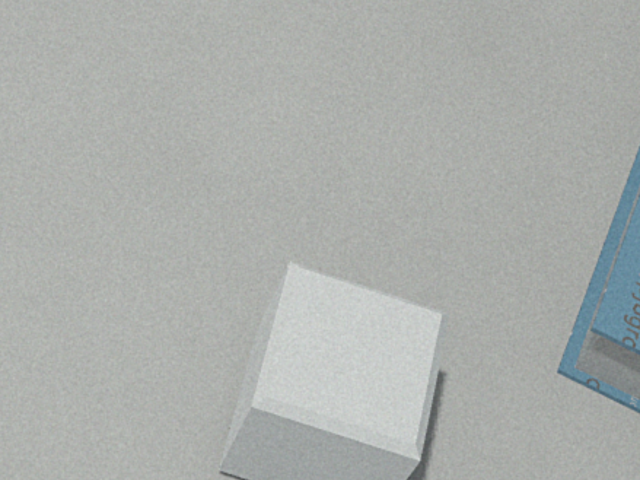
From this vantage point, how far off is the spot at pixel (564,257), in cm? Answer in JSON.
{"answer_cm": 27}
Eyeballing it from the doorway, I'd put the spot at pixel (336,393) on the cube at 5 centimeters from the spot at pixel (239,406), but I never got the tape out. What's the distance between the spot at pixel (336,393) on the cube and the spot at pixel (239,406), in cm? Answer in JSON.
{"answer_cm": 2}
